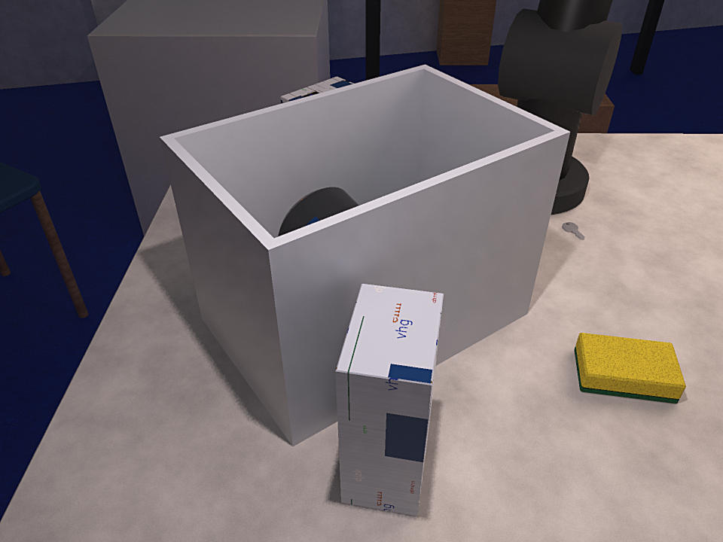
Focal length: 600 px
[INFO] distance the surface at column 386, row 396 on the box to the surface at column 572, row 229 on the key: 48.9 cm
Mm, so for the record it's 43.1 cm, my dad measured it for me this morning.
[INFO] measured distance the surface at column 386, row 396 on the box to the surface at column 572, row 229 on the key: 43.1 cm
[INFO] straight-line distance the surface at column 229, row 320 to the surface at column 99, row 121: 233.6 cm
